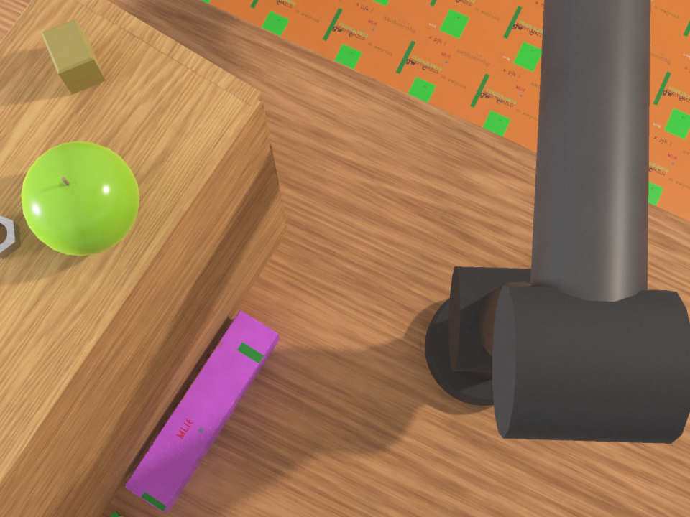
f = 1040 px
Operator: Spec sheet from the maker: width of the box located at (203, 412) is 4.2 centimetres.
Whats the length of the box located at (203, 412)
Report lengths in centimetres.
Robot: 17.8 centimetres
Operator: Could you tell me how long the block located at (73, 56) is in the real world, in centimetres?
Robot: 4.1 centimetres
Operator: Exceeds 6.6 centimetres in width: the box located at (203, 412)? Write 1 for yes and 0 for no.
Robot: 0
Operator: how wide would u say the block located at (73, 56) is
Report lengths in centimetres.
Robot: 2.3 centimetres
